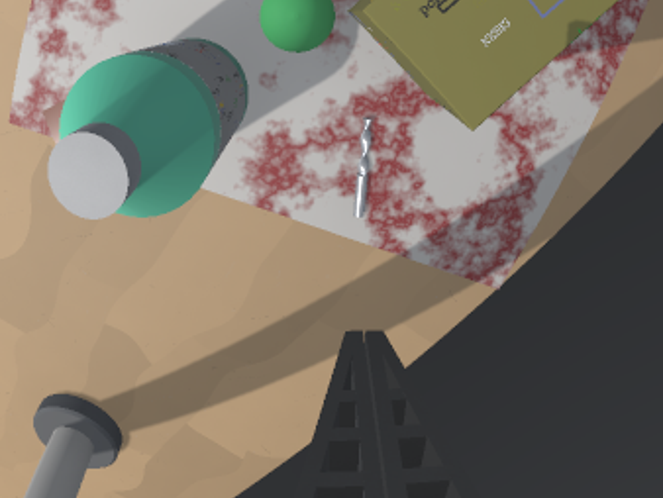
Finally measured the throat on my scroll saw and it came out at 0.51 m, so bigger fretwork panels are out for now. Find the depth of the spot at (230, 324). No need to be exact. 0.35 m.
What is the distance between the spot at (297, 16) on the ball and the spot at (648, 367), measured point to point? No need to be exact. 0.58 m.
